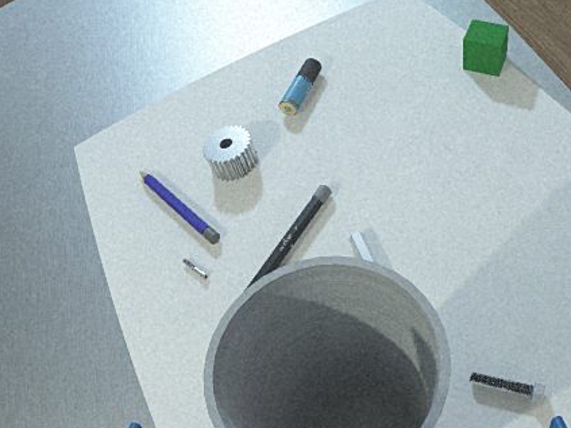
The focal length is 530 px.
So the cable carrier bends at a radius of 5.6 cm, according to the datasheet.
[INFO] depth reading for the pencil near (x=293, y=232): 30.8 cm
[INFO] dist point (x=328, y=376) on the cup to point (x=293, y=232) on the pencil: 10.5 cm
